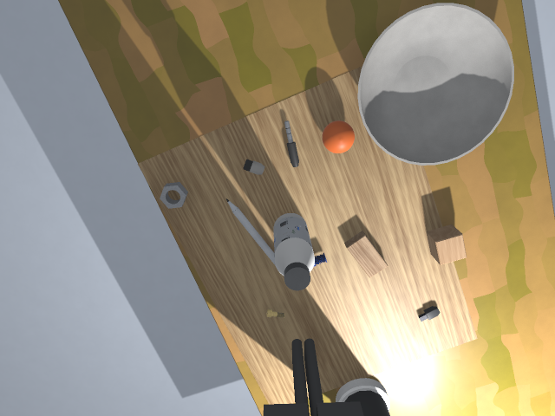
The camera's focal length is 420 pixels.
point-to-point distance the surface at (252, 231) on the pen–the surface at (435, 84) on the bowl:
12.6 inches
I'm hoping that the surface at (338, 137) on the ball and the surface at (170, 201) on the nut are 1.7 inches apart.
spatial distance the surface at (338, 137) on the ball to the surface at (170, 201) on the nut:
9.8 inches
